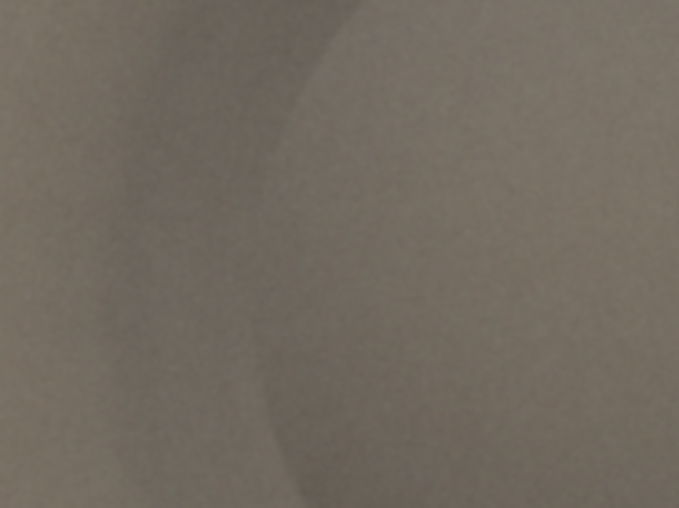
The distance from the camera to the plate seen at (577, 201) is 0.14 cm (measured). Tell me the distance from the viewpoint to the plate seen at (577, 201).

Roughly 0.14 m. The 0.14 cm figure must have the wrong number or unit.

